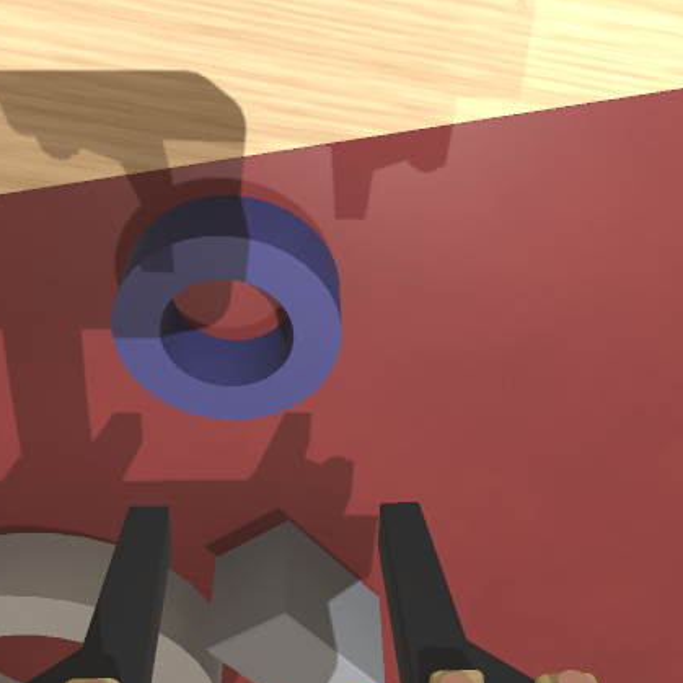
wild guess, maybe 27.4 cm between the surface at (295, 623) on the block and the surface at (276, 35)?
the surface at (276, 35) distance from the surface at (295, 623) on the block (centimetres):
16.1
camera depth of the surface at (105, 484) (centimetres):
25.8
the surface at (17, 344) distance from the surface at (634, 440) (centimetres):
17.7
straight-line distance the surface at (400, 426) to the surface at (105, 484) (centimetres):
9.3
